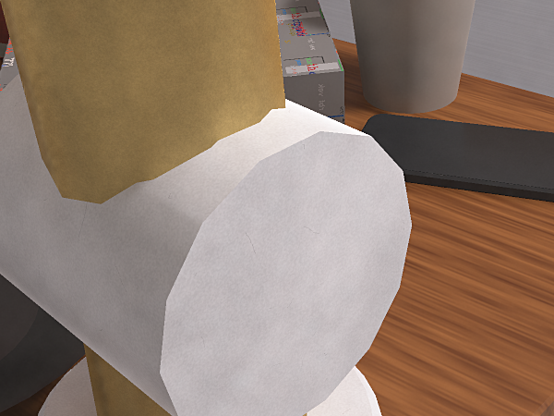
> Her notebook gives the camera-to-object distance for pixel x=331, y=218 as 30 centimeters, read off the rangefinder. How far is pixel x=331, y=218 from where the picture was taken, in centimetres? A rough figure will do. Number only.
30
